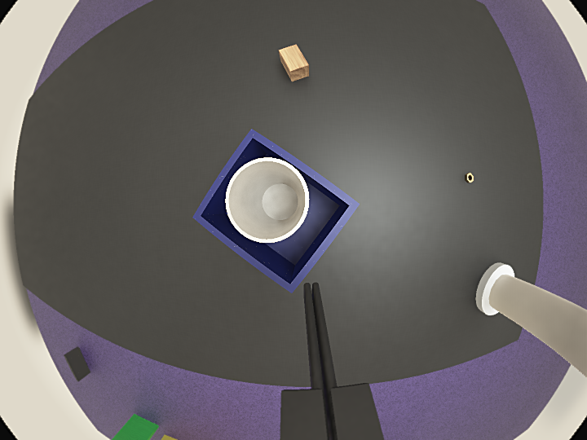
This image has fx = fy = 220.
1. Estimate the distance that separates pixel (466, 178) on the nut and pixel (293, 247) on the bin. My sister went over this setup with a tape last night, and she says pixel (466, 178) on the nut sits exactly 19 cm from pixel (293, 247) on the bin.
Straight line: 19 cm.
